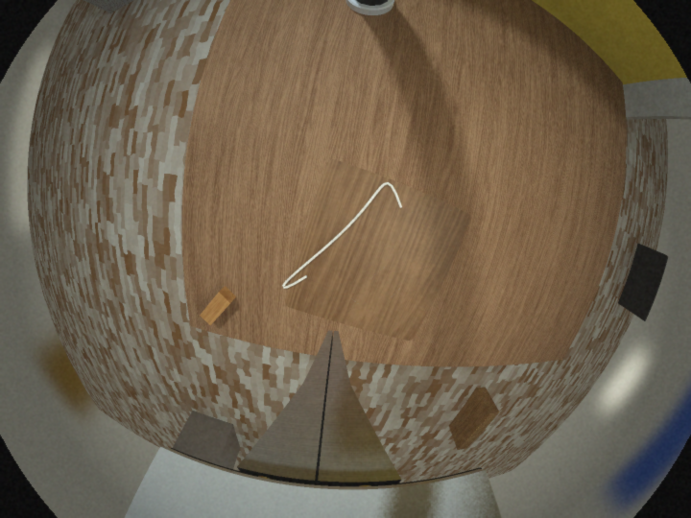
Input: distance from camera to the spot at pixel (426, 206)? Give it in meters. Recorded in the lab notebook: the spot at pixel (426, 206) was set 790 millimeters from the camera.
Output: 0.79 m from the camera.
